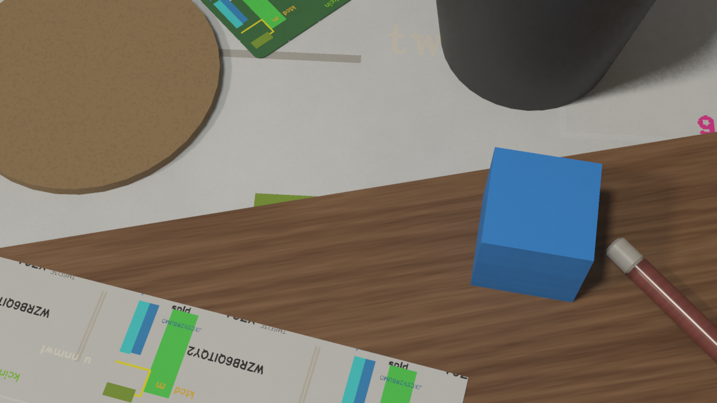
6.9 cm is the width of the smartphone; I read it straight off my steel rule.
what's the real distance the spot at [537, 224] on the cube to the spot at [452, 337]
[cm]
roughly 4.7 cm
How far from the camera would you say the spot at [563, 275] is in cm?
roughly 30.2 cm
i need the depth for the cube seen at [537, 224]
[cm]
roughly 29.5 cm
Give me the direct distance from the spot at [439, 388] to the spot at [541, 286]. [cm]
roughly 4.5 cm
